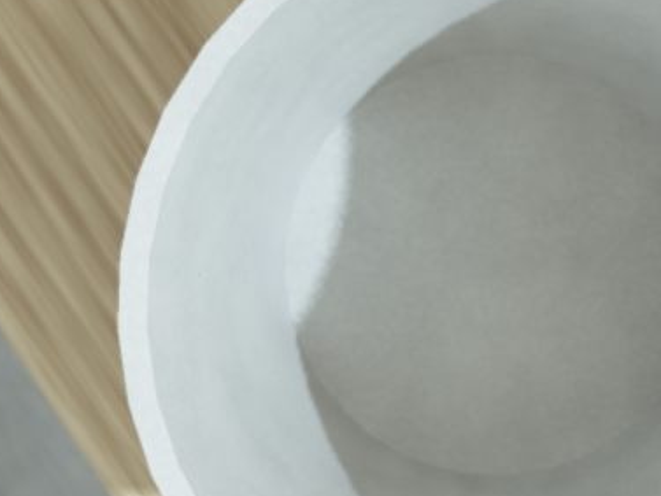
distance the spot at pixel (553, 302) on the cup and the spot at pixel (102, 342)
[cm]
approx 6.3 centimetres
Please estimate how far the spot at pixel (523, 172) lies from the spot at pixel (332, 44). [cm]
6.2 centimetres
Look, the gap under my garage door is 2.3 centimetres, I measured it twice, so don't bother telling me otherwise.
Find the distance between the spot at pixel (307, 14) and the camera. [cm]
Approximately 31.4 centimetres.
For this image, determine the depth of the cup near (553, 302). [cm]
Depth: 39.5 centimetres.
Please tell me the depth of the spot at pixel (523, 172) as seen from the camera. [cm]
39.4 centimetres, roughly.
